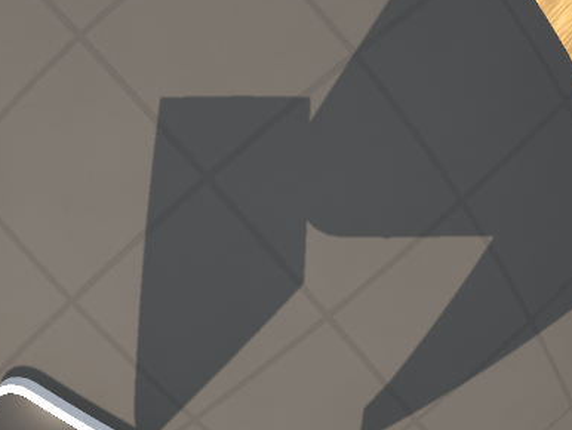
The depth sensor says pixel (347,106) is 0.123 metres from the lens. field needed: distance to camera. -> 0.123 metres
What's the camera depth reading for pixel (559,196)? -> 0.137 metres
